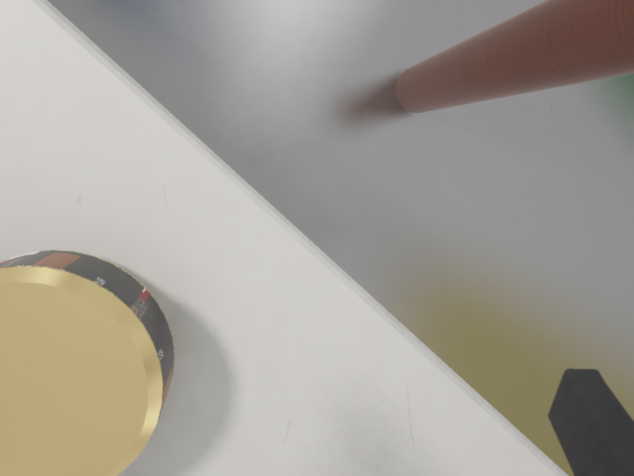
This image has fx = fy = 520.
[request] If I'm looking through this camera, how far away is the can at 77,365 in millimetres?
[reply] 171 mm
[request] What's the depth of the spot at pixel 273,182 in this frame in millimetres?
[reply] 1018 mm
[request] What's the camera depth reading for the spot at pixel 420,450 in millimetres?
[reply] 232 mm
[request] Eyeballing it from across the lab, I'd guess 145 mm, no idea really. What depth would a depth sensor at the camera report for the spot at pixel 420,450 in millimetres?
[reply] 232 mm
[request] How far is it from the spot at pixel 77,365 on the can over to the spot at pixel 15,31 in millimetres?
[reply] 119 mm
